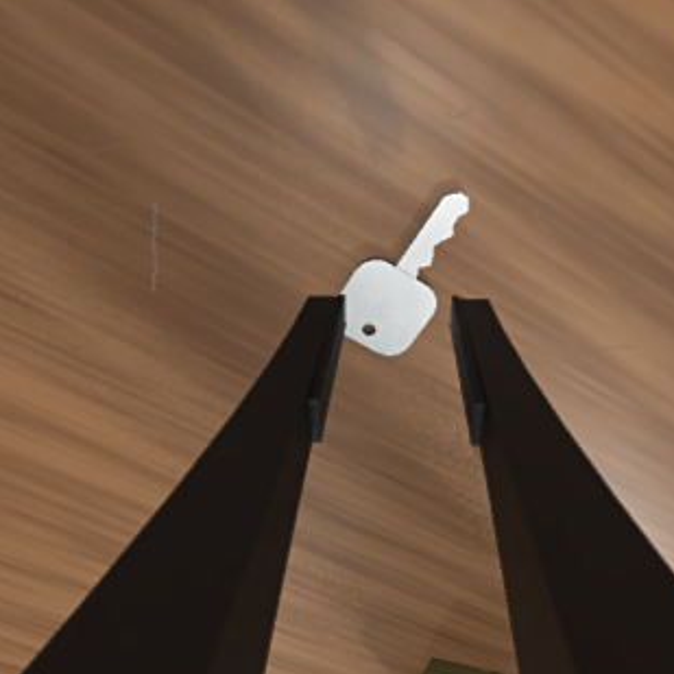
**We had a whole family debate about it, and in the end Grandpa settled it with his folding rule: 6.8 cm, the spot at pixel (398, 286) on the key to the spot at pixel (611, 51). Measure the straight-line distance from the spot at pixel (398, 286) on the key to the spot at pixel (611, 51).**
6.8 cm

